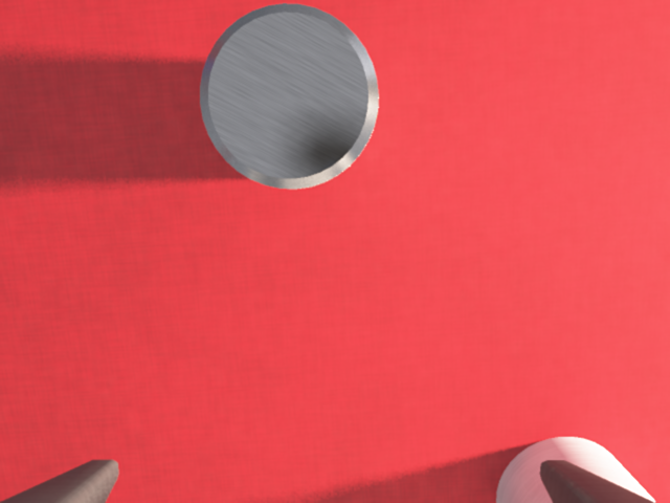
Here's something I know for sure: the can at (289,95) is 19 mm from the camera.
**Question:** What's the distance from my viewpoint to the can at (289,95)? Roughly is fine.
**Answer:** About 19 cm, going by the photo. Is 19 mm a typo?

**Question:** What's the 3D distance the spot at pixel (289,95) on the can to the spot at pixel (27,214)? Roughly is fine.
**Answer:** 22 cm.

